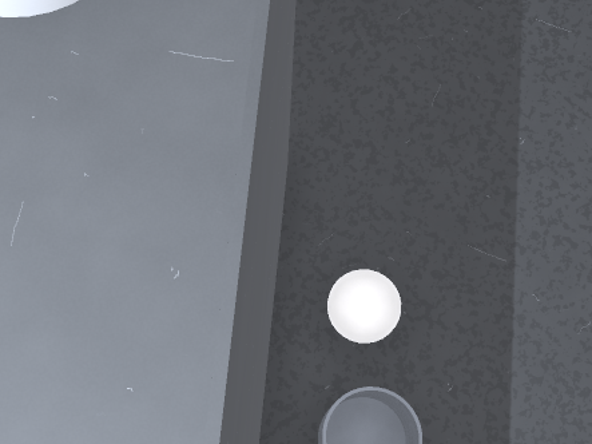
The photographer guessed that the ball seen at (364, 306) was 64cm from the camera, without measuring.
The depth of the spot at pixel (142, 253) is 25cm.
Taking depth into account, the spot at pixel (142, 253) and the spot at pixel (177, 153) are 3cm apart.
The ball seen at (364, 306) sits 81cm from the camera.
